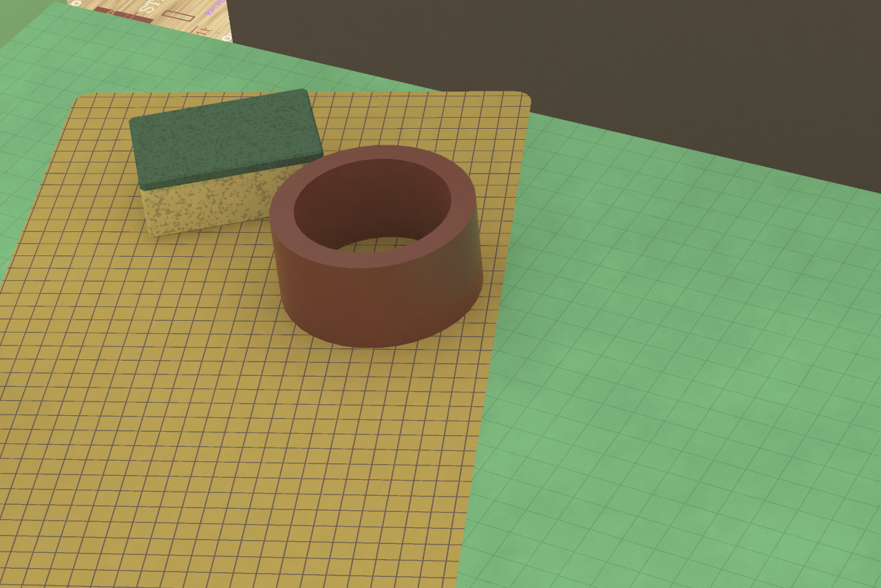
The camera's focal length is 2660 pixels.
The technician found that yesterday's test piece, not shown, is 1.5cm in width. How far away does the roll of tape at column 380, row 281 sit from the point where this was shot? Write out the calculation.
Physical size: about 9.8 cm
Edge pixels: (274, 257), (479, 235)
Size in pixels = sqrt((479 - 274)^2 + (257 - 235)^2) = 206 px
Depth = focal length * physical size / size in pixels = 2660 * 9.8 / 206 = 126.5 cm
